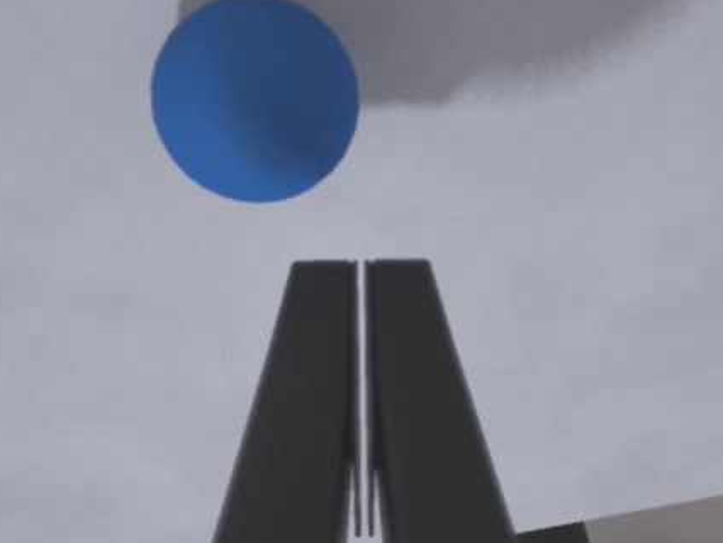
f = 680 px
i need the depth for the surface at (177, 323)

21cm.

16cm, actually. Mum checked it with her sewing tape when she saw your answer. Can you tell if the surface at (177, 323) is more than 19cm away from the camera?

No.

